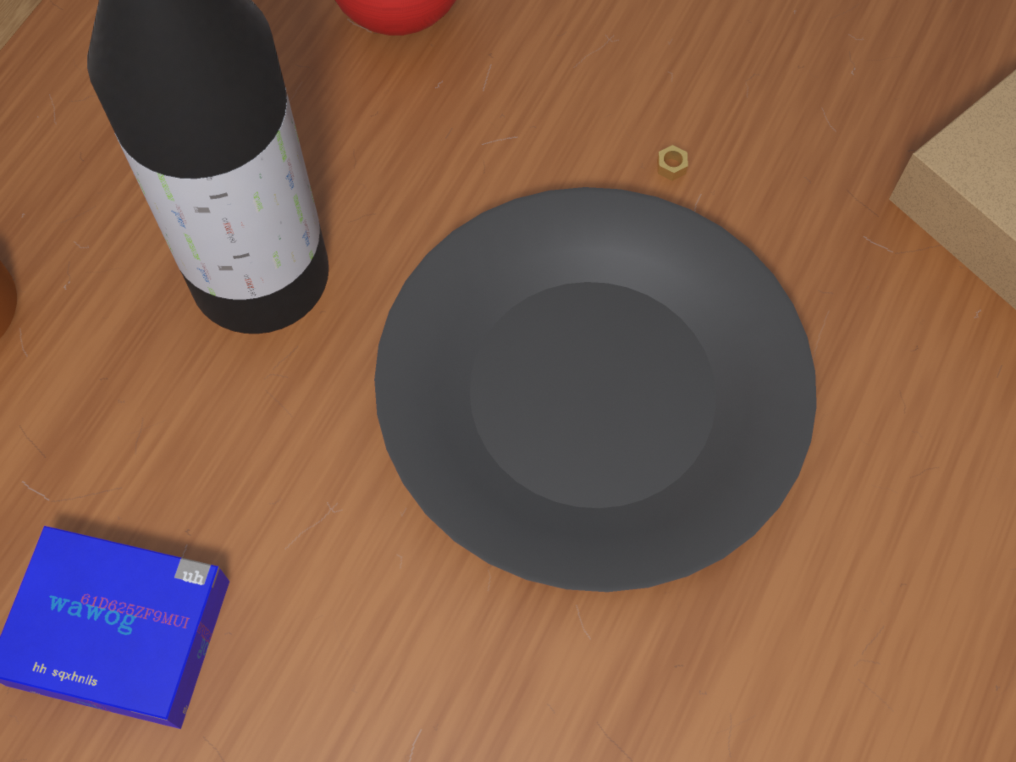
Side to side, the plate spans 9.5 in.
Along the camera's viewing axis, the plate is 28.2 in out.
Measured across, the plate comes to 9.5 in.
